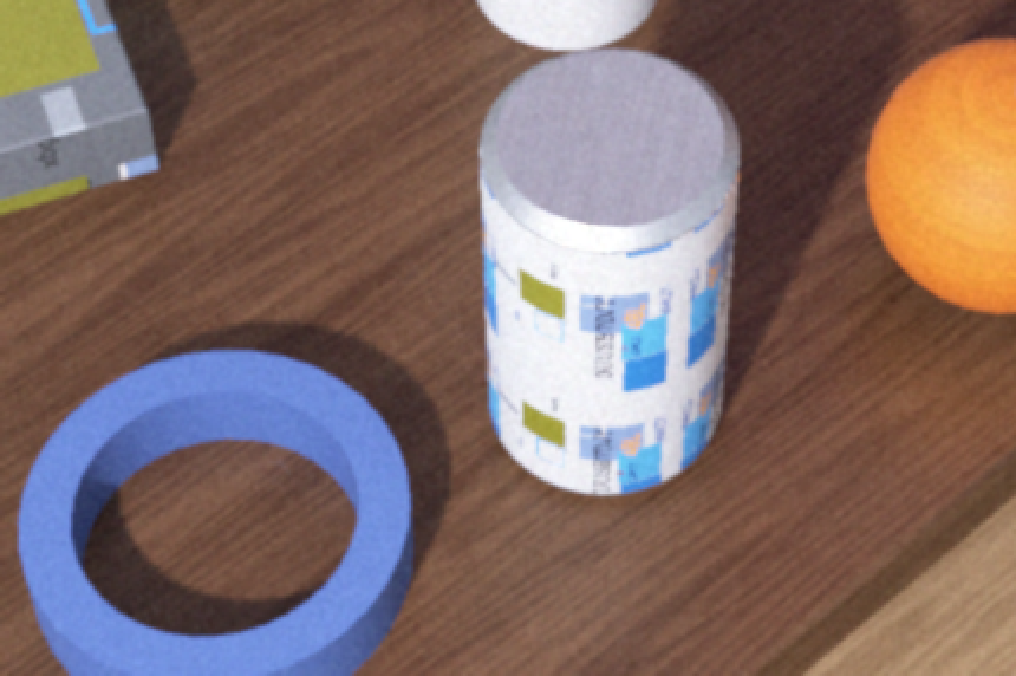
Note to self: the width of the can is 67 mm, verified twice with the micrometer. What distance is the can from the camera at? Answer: 767 mm
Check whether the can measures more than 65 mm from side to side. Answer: yes
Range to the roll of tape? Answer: 853 mm
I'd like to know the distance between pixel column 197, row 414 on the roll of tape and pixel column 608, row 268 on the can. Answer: 159 mm
